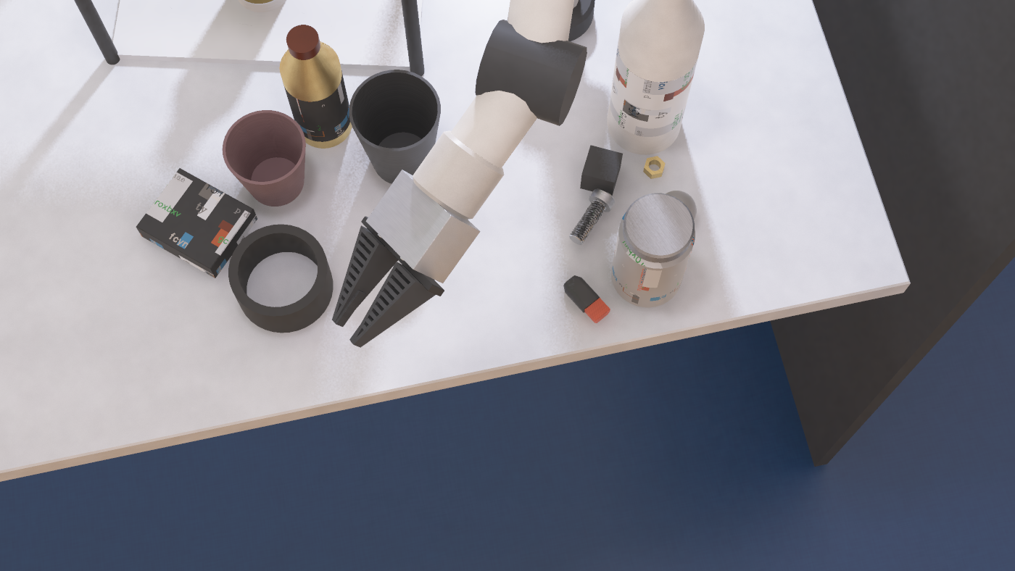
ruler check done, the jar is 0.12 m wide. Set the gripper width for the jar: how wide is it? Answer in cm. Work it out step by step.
Physical size ≈ 12.0 cm (your figure)
So the width is 12.0 cm.
